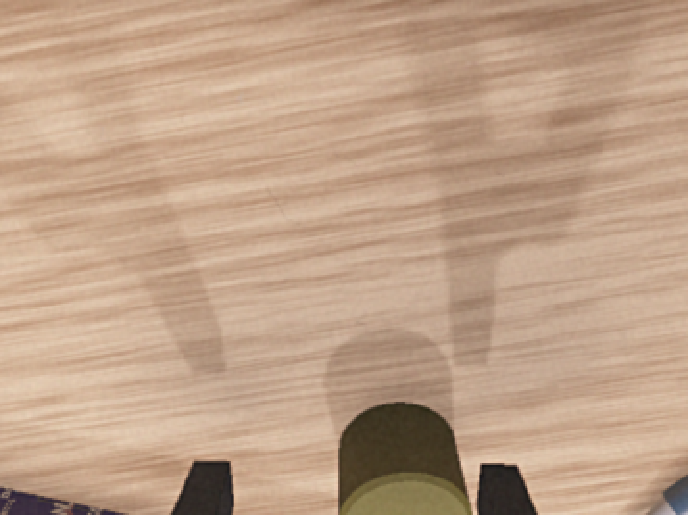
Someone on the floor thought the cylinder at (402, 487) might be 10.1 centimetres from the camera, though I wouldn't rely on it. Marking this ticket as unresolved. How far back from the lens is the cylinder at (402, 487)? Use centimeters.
approx. 12.9 centimetres

